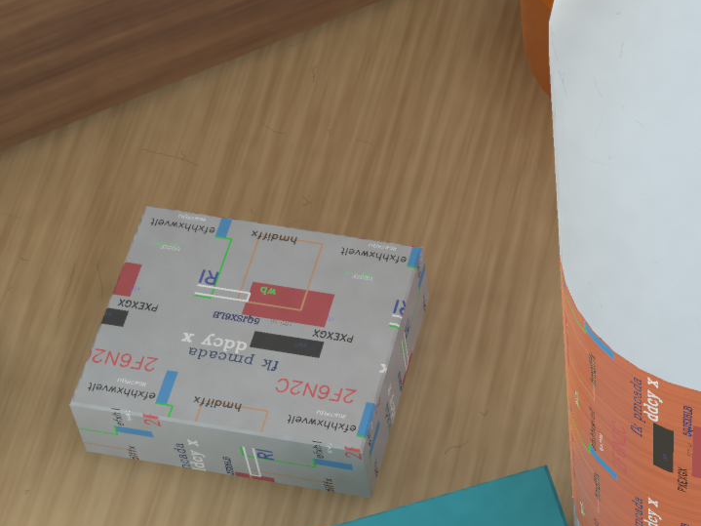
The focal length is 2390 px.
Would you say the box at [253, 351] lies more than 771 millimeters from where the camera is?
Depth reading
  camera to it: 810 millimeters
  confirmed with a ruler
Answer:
yes
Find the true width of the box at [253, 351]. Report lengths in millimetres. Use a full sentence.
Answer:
Measured across, the box at [253, 351] comes to 106 millimeters.
